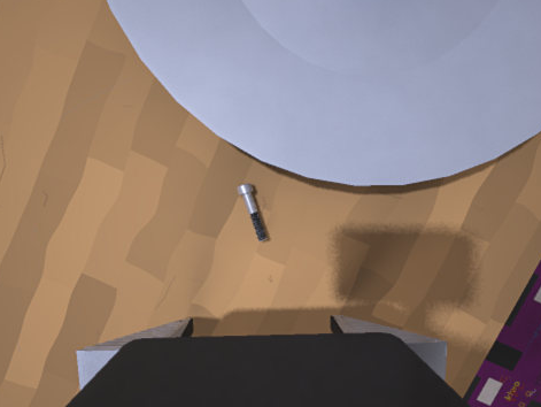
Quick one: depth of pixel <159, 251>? 13.7cm.
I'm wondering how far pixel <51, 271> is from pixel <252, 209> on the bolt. 11cm.
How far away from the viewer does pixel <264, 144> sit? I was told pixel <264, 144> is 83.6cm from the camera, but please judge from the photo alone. 12.4cm.
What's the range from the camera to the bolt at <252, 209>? 13.4cm.
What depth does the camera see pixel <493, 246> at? 15cm.
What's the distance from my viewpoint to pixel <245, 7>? 13.7cm.
